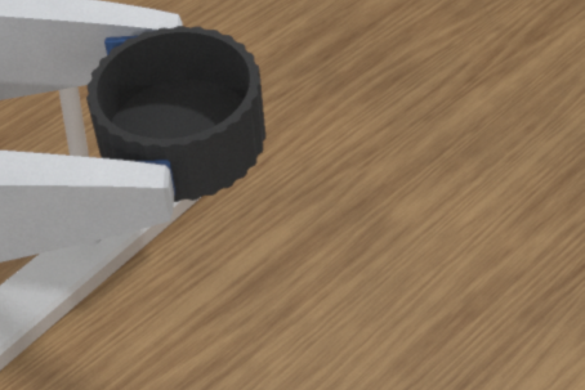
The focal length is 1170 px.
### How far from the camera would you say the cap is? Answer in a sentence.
Seen from the camera, the cap lies at a depth of 26 cm.

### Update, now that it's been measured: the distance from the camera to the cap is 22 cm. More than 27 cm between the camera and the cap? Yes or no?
No.

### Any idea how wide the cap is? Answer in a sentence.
For the cap, the width is 3 cm.

